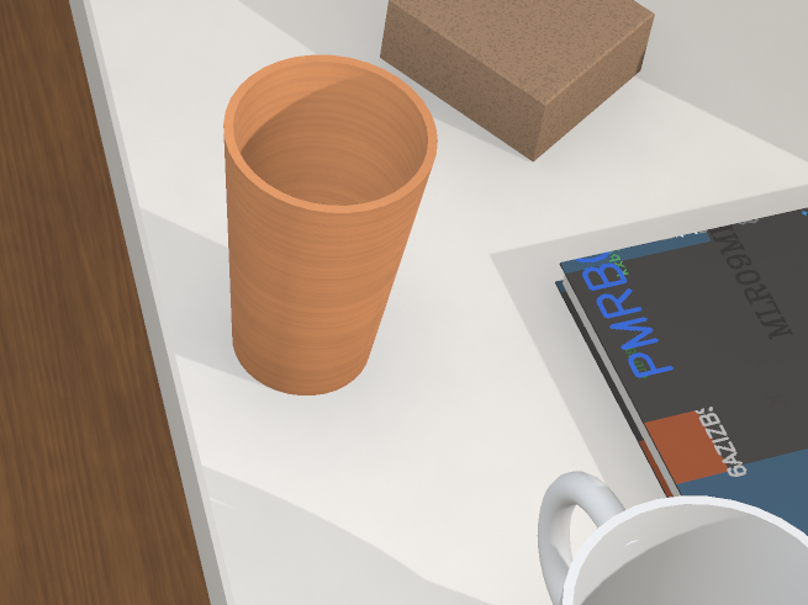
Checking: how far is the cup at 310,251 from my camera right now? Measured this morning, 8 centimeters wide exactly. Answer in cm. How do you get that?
True span ≈ 8.0 cm (given)
Edge pixels: (226, 195), (403, 253)
Span in the image = sqrt((403 - 226)^2 + (253 - 195)^2) = 186 px
Focal length ≈ 3090 px
Depth = focal length * true span / span in the image = 3090 * 8.0 / 186 = 132.9 cm
